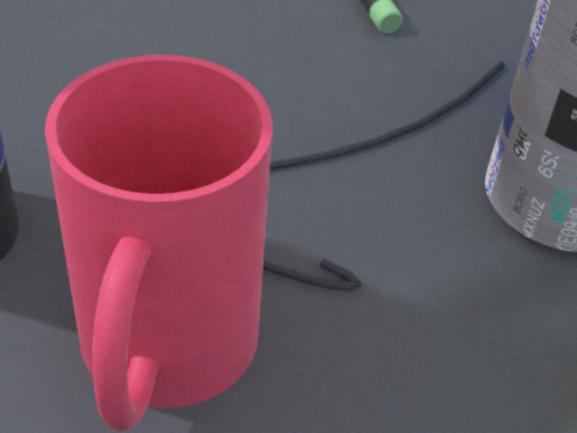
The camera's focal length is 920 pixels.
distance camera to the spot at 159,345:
30.9 cm.
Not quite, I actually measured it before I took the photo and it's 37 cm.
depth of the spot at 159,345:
37 cm.
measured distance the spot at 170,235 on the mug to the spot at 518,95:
20.8 cm.
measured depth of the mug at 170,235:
32.4 cm.
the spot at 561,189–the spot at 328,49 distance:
20.4 cm.
